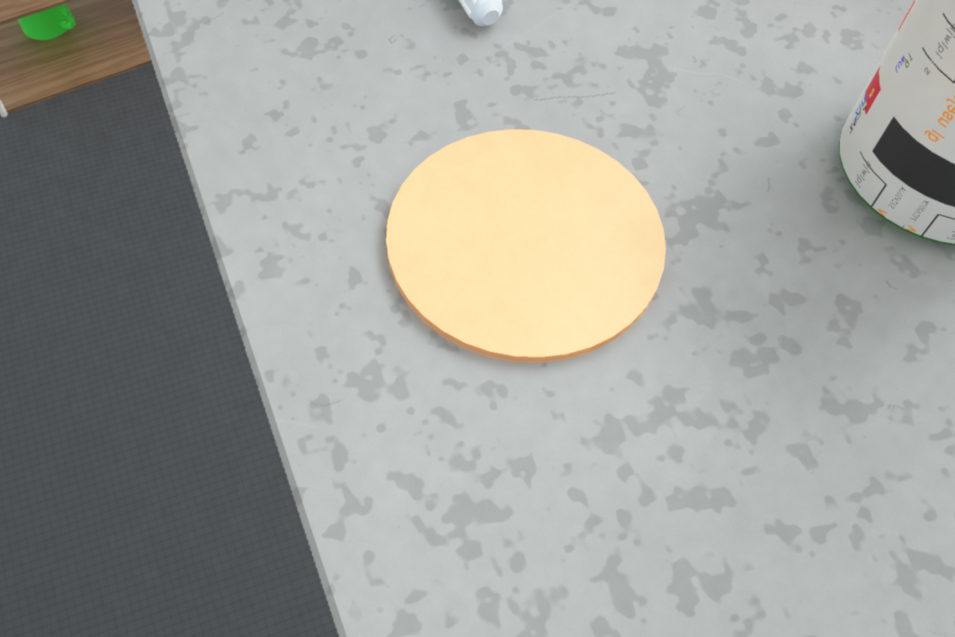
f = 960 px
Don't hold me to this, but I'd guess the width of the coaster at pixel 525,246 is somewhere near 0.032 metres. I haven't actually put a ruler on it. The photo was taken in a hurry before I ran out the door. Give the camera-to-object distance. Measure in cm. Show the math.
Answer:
True size ≈ 9.8 cm
Opposite edges: (387, 246), (664, 246)
Size in pixels = 664 - 387 = 277 px
Depth = focal length × true size / size in pixels = 960 × 9.8 / 277 = 34.0 cm
